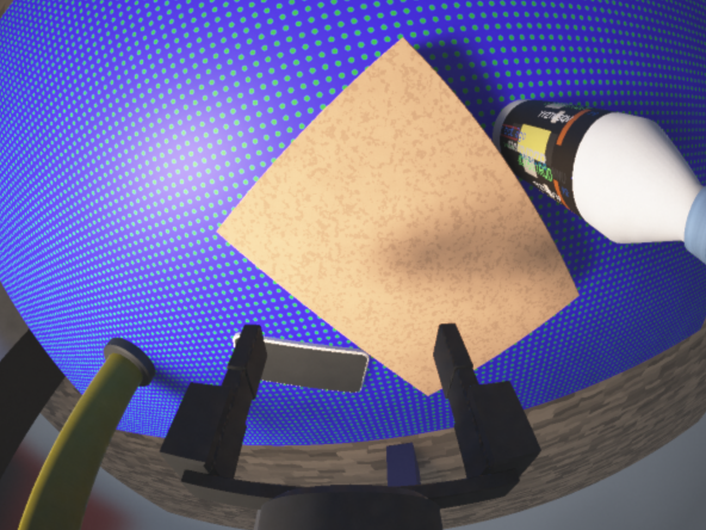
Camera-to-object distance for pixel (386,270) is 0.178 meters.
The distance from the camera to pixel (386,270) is 0.178 meters.
